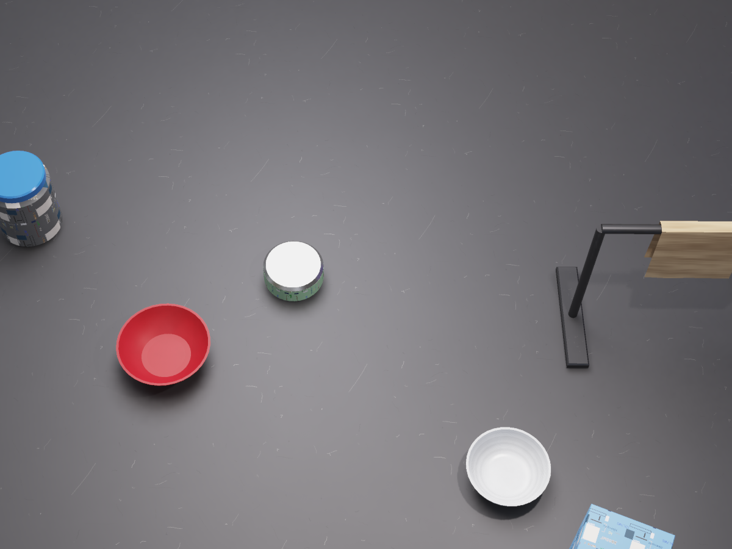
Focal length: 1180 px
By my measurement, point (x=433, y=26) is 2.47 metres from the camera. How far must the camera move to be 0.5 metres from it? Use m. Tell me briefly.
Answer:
Going by the figure you gave, it's 1.97 metres.
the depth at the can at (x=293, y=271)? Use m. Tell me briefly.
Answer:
It's 2.08 metres away.
